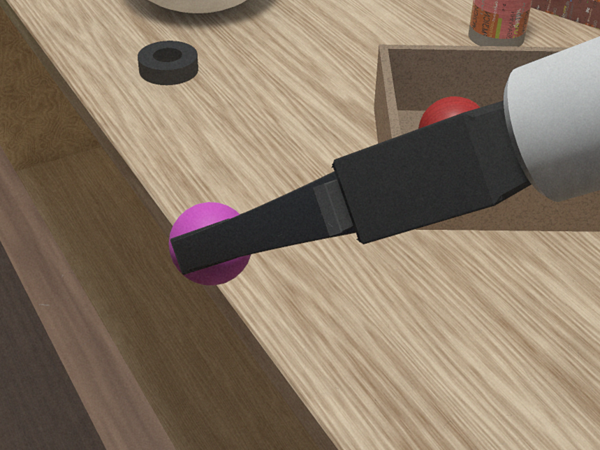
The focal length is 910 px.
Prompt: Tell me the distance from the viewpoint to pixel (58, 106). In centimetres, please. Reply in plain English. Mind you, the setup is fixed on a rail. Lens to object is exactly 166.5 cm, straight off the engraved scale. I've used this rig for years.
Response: Seen from the camera, pixel (58, 106) lies at a depth of 166.5 cm.

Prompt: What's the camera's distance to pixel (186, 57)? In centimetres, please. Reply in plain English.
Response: Pixel (186, 57) has a depth from the camera of 83.6 cm.

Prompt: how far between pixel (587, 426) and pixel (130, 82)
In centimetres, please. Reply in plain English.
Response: The straight-line distance between pixel (587, 426) and pixel (130, 82) is 50.2 cm.

